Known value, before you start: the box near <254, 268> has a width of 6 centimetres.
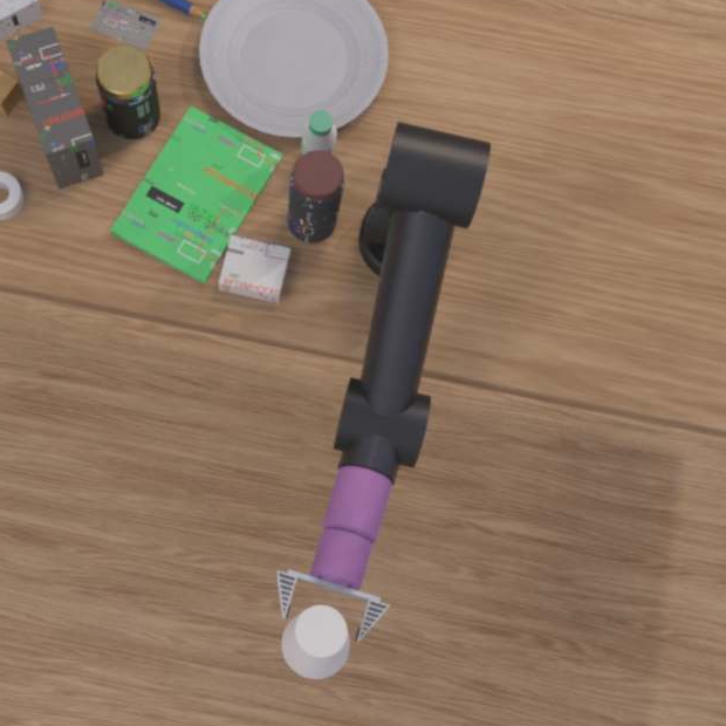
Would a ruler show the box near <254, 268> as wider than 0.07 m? No.
